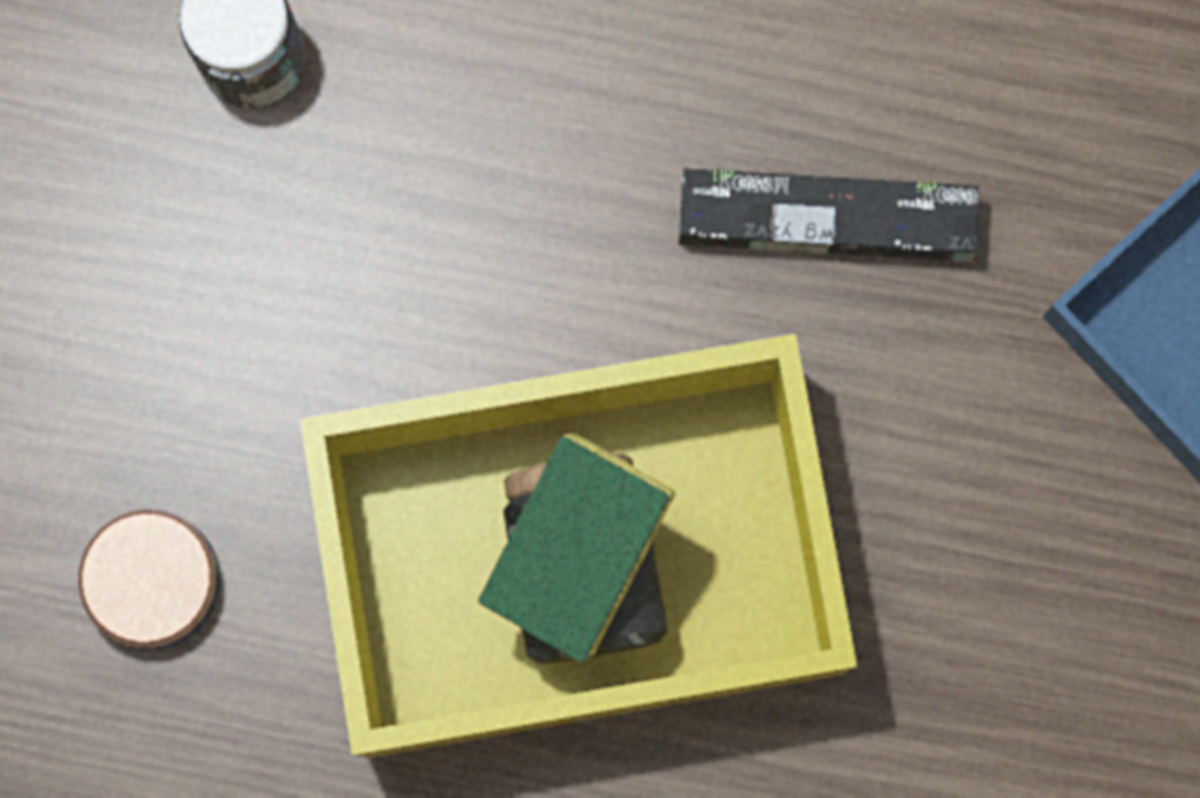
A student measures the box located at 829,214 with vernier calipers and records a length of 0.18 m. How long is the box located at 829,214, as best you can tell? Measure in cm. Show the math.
True span = 18.0 cm (from the question)
So the length is 18.0 cm.
